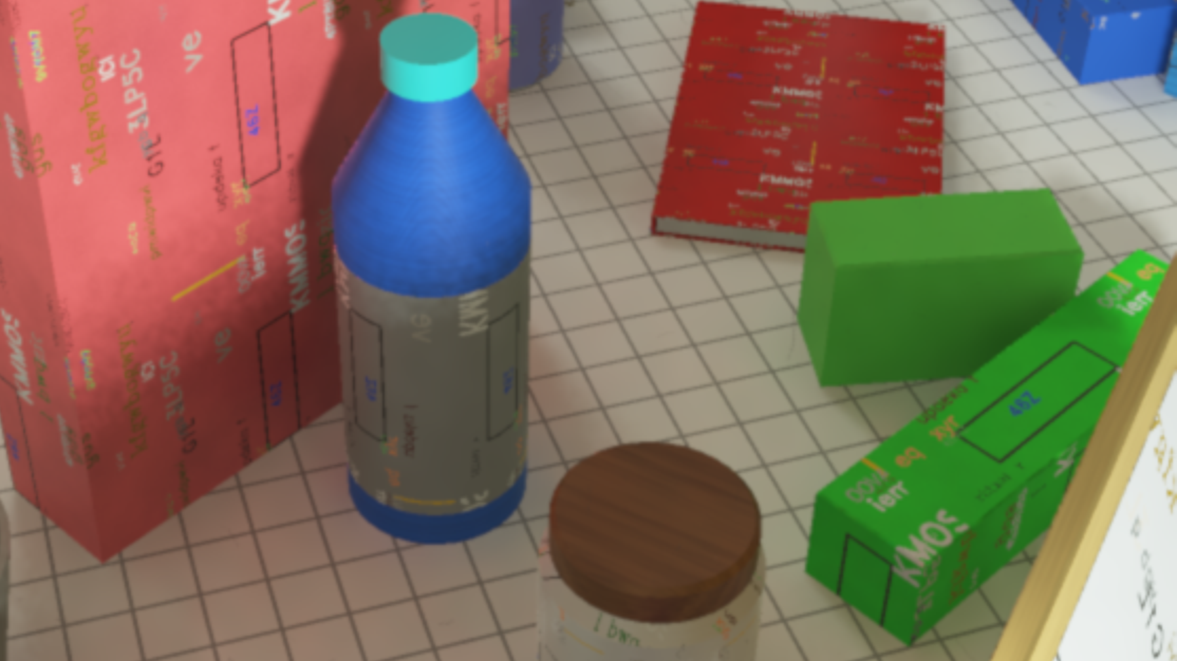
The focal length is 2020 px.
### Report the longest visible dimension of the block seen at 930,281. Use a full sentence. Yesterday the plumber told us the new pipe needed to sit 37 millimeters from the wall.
The true length of the block seen at 930,281, not its pixel size, is 104 millimeters.

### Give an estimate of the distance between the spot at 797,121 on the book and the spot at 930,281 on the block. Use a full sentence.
The straight-line distance between the spot at 797,121 on the book and the spot at 930,281 on the block is 166 millimeters.

